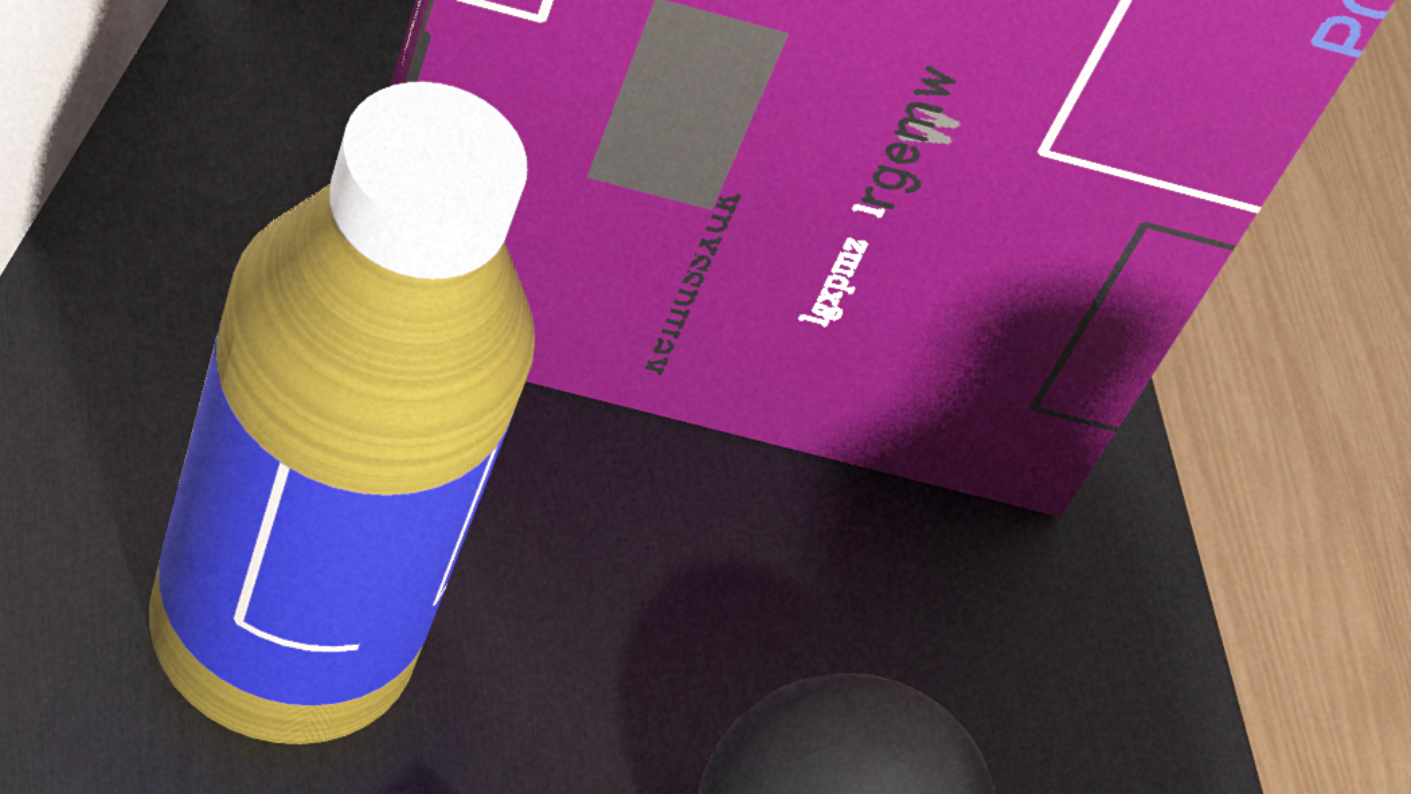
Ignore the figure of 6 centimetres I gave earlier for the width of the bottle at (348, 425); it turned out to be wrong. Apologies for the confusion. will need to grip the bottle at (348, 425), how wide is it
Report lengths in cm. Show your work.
Distance from the camera ≈ 59.2 cm
Edge pixels: (211, 358), (492, 465)
Apparent size = √((492 - 211)² + (465 - 358)²) = 301 px
Focal length ≈ 3440 px
Real size = distance from the camera × apparent size / focal length = 59.2 × 301 / 3440 = 5.2 cm
